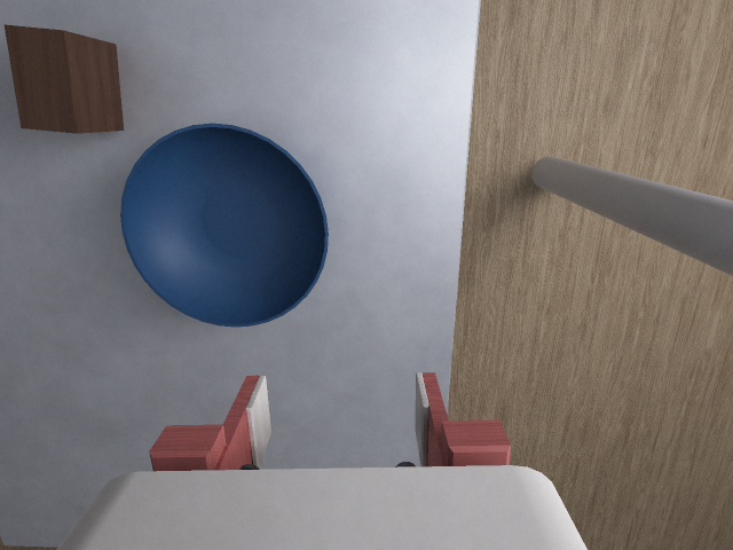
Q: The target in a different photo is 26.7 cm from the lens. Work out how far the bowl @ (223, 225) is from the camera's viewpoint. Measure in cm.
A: 44.2 cm
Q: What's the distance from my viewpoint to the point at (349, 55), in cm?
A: 39.2 cm
